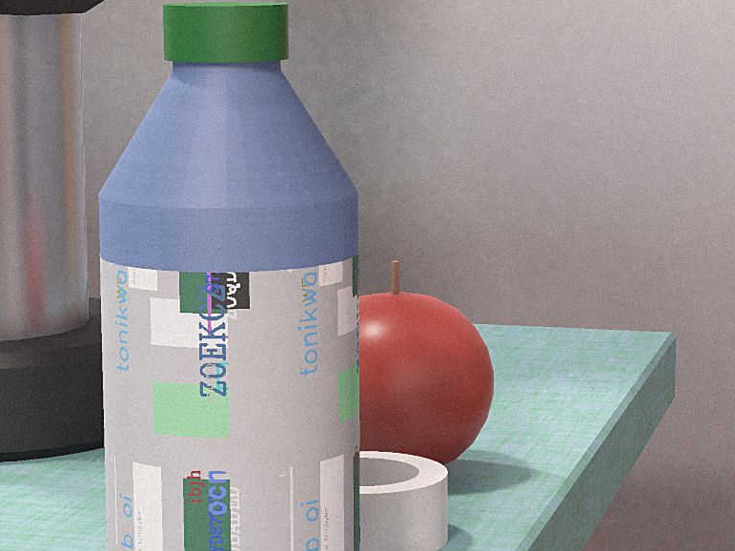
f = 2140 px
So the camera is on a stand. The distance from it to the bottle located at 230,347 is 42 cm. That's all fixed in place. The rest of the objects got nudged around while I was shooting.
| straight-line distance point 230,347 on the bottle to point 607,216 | 53 cm |
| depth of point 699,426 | 94 cm |
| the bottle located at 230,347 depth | 42 cm |
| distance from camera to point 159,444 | 43 cm |
